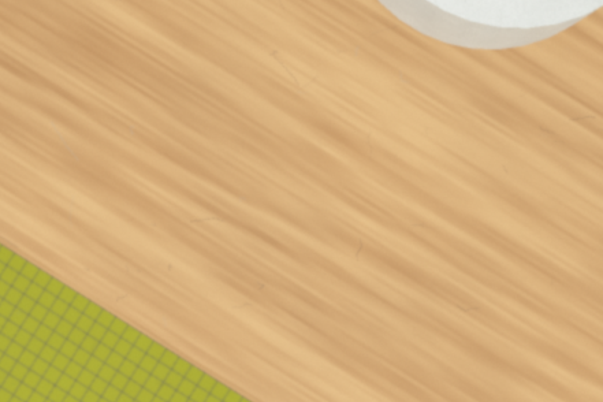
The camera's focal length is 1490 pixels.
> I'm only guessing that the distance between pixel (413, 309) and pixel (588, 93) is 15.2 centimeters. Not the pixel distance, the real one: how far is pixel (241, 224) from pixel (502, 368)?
9.9 centimeters
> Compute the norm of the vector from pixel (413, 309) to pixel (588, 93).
9.3 centimeters
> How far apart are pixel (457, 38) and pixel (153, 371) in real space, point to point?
73.8 centimeters
